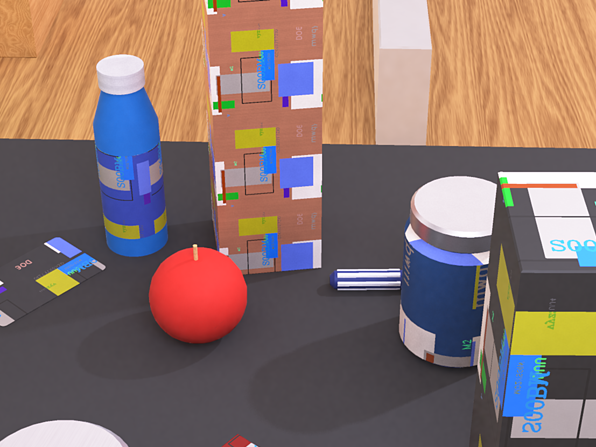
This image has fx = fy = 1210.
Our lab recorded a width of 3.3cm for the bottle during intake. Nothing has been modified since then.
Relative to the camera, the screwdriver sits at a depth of 62.5cm.
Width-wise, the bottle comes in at 3.3cm.
